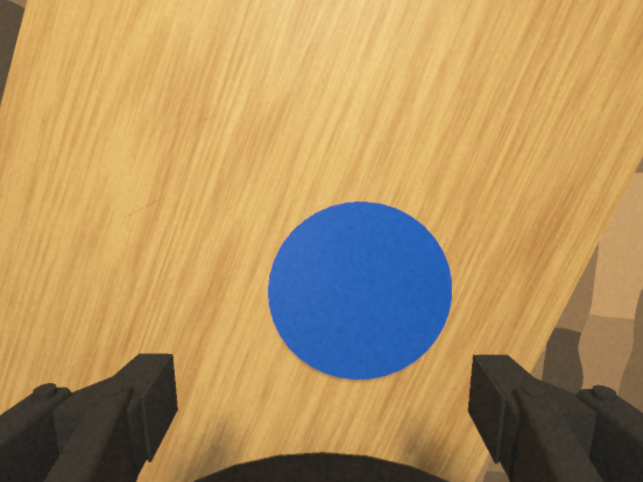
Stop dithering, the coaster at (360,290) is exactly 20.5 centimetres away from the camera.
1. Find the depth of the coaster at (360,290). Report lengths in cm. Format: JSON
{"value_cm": 20.5}
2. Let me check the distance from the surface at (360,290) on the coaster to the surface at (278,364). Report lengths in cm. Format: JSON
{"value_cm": 5.5}
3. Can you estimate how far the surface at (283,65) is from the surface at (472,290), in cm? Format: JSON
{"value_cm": 13.4}
